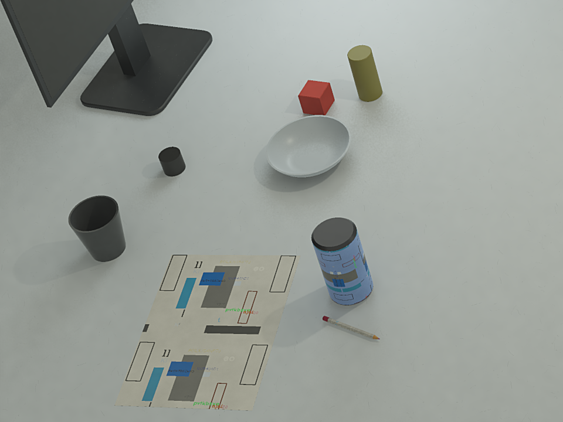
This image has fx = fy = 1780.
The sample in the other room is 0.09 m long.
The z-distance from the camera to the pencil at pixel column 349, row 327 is 2.53 m.
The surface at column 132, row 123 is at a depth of 2.99 m.
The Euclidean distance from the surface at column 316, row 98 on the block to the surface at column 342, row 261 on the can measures 0.44 m.
